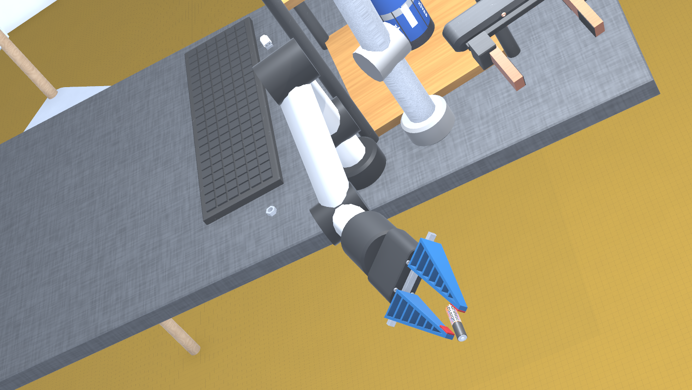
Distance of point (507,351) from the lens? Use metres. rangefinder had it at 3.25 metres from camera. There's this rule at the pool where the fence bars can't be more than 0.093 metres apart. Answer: 3.25 metres.
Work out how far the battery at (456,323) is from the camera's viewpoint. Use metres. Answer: It's 1.71 metres away.
